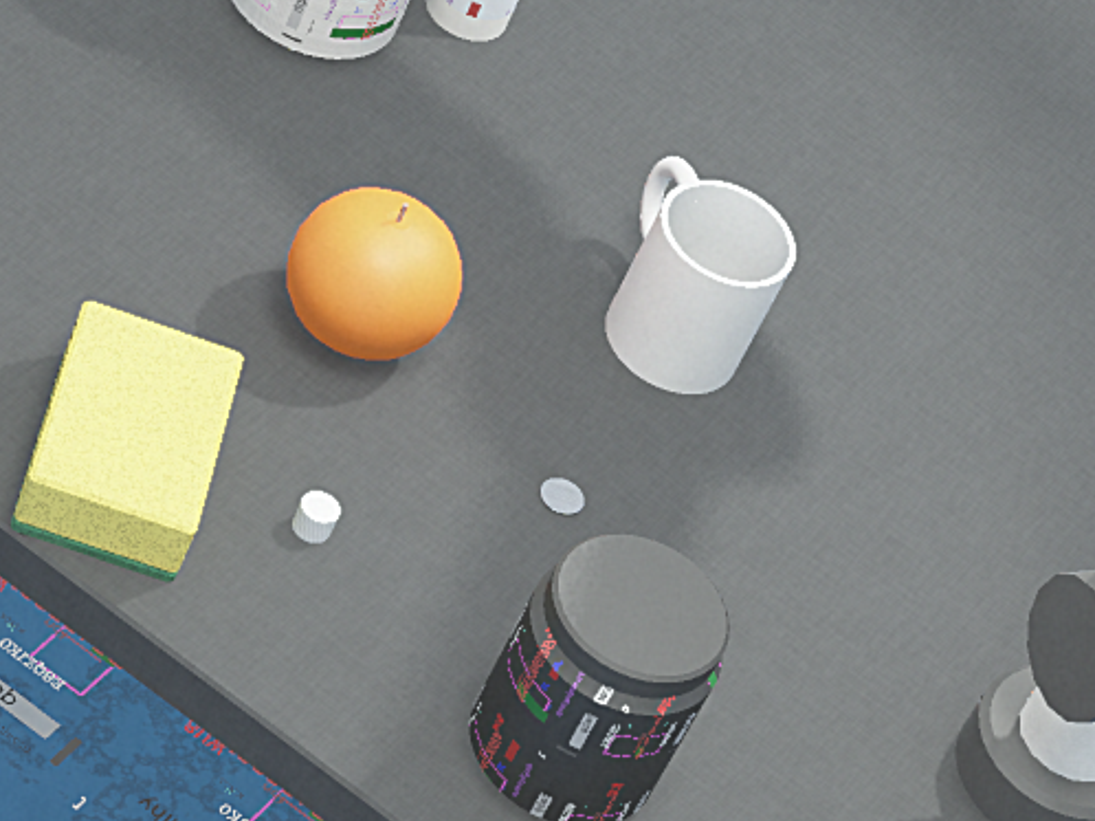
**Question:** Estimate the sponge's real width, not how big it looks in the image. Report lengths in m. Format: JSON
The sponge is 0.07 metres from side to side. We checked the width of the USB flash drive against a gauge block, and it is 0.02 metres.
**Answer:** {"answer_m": 0.07}

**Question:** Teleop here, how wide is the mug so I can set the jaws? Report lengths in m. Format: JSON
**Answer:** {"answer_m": 0.06}

